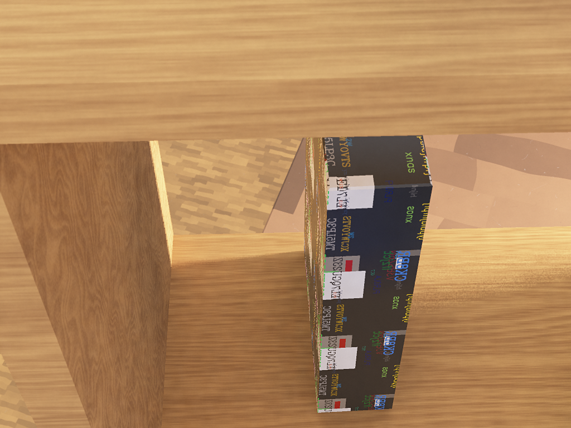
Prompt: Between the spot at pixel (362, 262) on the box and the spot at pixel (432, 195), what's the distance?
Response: roughly 634 mm

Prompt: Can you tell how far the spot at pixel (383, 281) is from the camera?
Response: roughly 392 mm

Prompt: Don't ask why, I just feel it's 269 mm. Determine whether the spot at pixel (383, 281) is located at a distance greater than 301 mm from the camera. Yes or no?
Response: yes

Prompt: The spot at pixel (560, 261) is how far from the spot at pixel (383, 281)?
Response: roughly 190 mm

